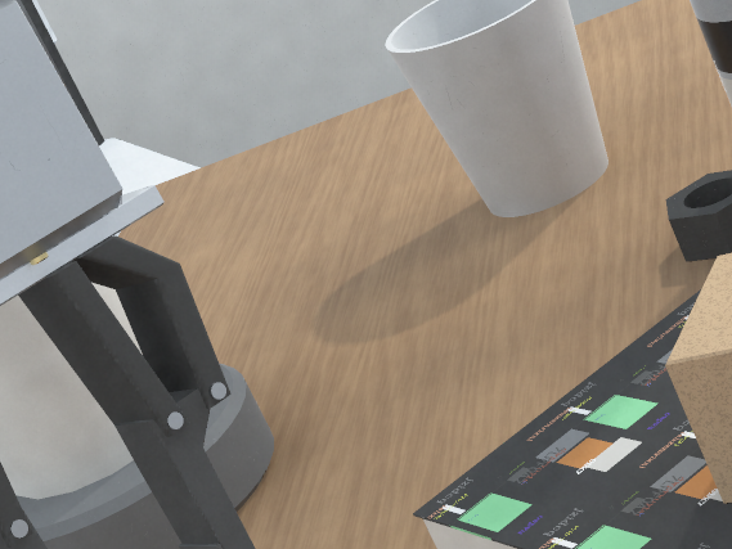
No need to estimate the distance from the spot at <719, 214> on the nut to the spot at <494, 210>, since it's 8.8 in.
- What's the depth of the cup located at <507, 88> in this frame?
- roughly 47.5 in
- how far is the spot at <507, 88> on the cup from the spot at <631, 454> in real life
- roughly 15 in
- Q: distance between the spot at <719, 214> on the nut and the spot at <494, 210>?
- 8.8 in
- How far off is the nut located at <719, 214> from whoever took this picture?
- roughly 42 in
